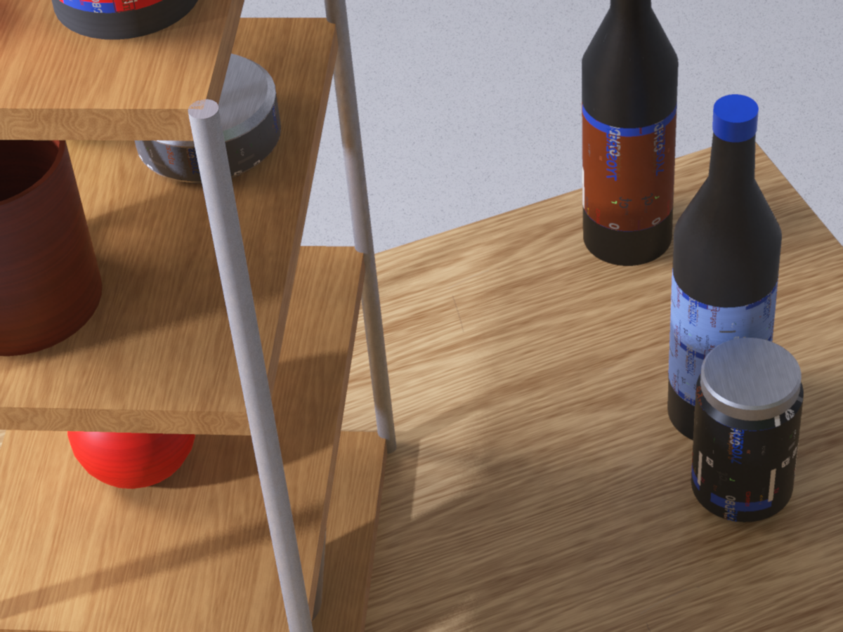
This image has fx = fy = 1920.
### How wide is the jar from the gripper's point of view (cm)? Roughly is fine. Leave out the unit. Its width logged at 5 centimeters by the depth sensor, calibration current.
5

